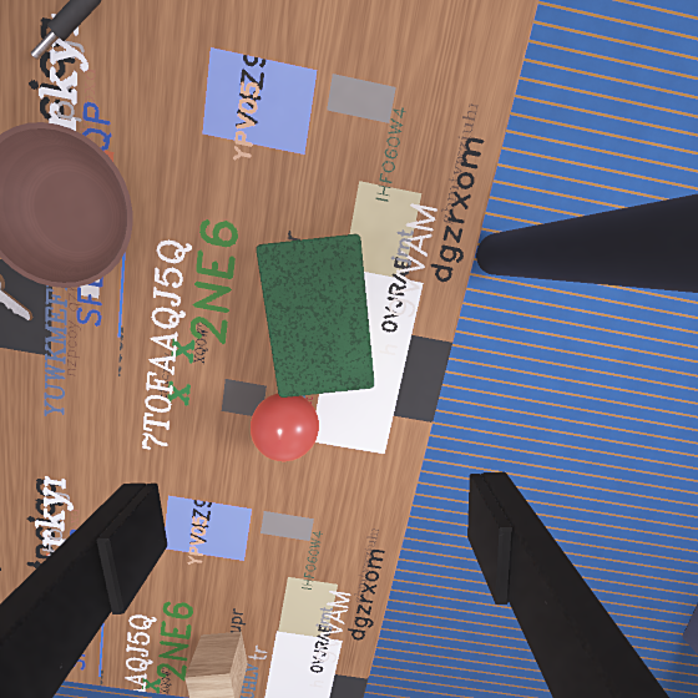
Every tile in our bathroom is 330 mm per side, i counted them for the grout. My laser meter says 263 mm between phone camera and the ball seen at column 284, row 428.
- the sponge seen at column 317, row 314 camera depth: 261 mm
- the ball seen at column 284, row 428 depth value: 263 mm
